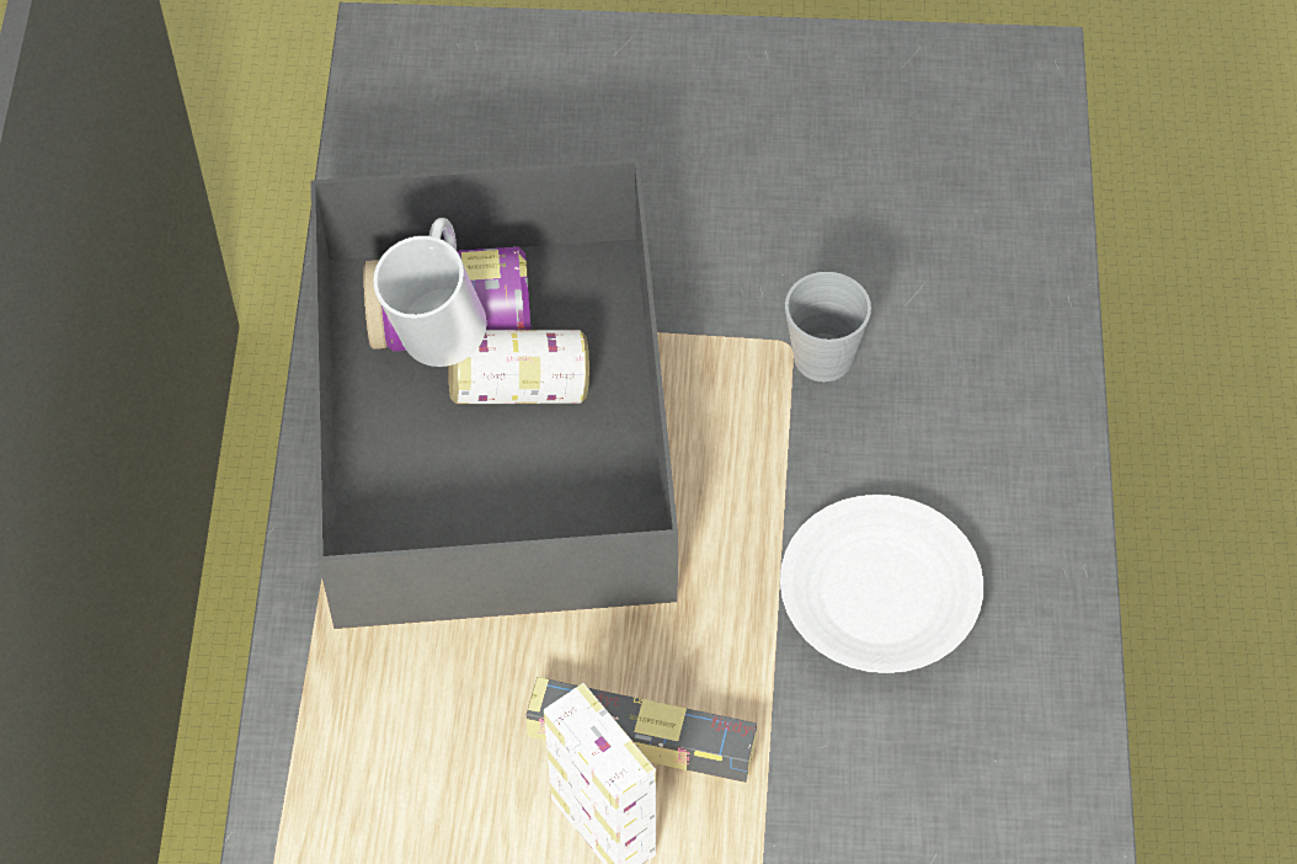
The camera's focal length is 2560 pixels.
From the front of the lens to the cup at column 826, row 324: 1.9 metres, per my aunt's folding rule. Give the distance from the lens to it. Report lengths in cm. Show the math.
Depth = 190.0 cm (as stated)
No estimate is needed, so the answer is 190.0 cm.
